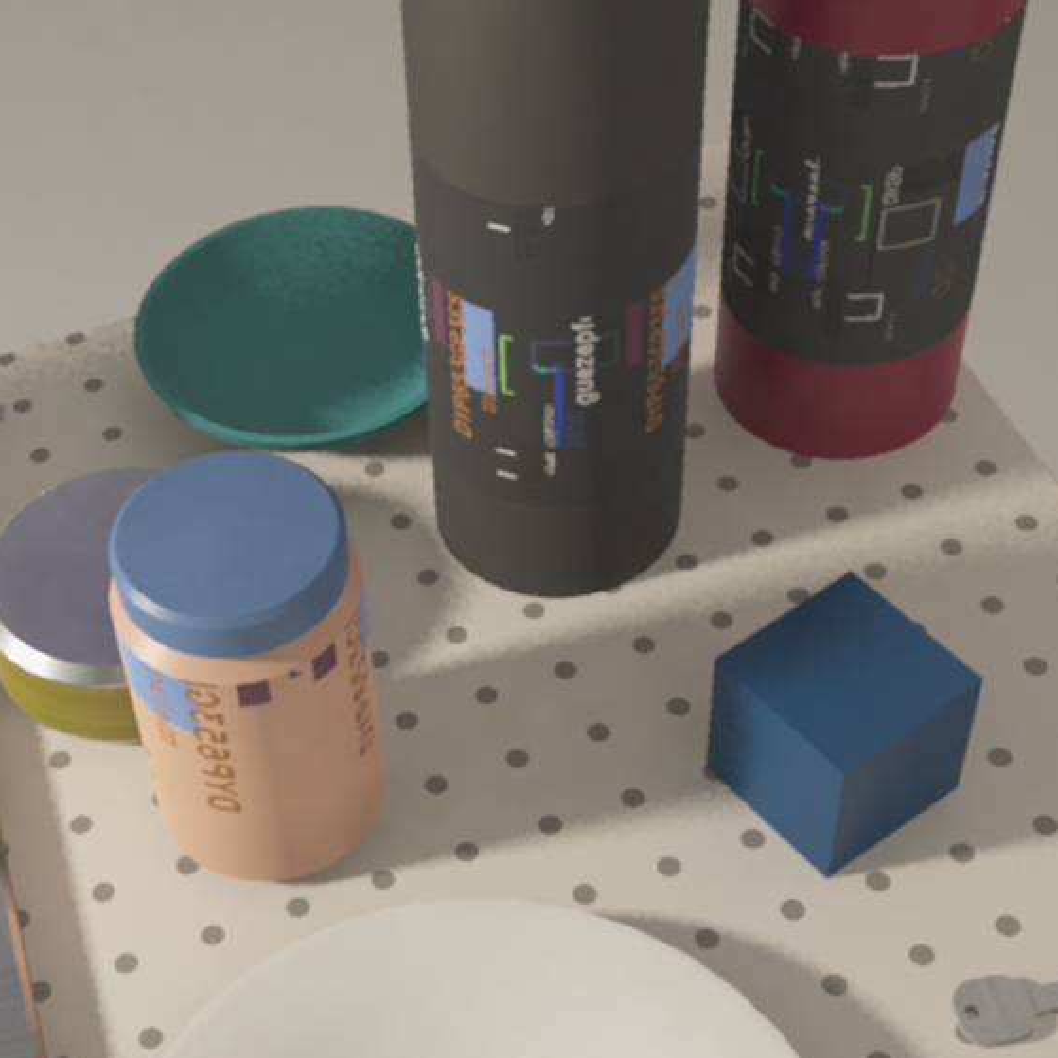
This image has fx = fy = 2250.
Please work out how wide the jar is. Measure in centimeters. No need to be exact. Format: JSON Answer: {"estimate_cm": 6}
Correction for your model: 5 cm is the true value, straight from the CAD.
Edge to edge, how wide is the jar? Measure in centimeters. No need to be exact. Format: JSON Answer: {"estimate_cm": 5}
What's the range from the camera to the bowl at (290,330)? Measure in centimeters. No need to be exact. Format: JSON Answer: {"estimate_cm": 62}
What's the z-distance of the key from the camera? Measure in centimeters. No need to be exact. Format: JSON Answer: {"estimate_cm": 47}
